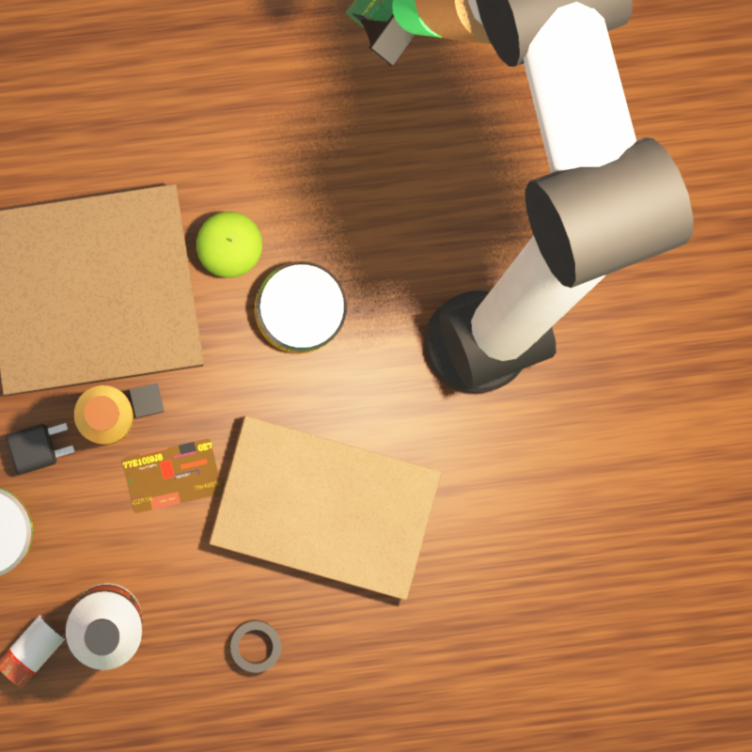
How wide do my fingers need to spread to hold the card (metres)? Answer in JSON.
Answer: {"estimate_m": 0.05}
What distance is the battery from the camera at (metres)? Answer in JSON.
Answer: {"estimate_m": 1.48}
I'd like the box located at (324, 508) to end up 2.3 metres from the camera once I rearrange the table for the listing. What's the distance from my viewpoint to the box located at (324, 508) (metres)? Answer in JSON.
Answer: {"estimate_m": 1.49}
